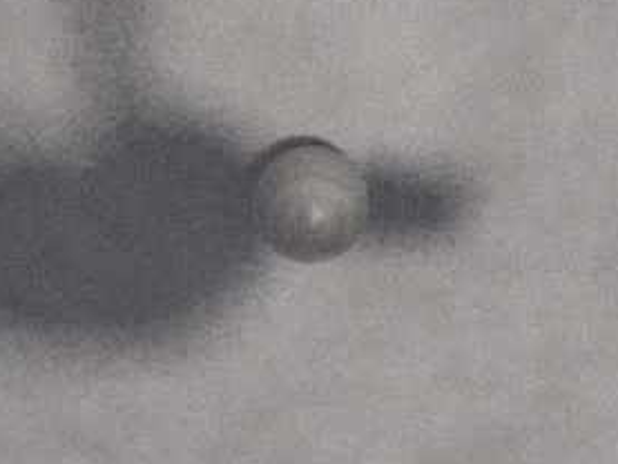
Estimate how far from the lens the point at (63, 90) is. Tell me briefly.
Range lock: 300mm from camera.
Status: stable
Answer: The z-distance from the camera to the point at (63, 90) is 300mm.
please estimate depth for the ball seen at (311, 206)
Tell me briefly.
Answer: The camera is separated from the ball seen at (311, 206) by 273mm.
